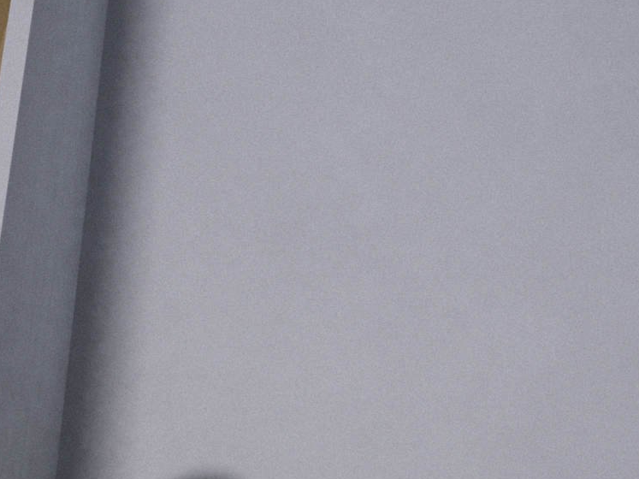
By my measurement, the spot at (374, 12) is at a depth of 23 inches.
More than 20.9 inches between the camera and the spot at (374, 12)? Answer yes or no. yes
